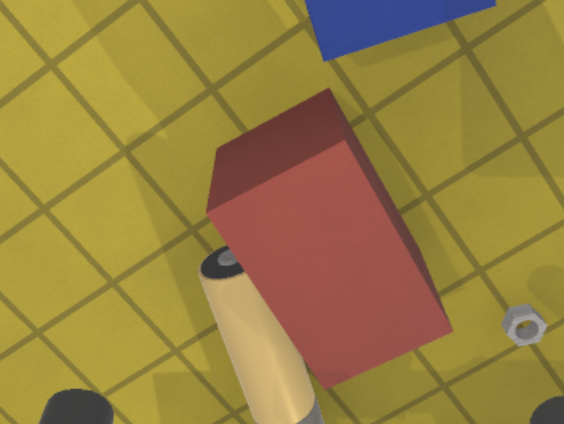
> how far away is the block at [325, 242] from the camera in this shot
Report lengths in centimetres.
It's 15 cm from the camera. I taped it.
15
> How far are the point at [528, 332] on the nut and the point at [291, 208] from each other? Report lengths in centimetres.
9.4
